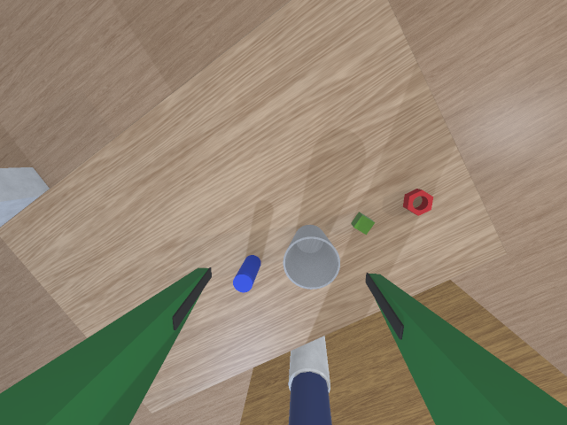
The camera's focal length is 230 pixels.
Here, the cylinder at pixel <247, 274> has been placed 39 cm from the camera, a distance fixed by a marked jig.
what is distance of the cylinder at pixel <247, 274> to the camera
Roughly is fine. 39 cm.
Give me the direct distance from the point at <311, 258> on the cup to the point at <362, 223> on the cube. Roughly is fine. 11 cm.
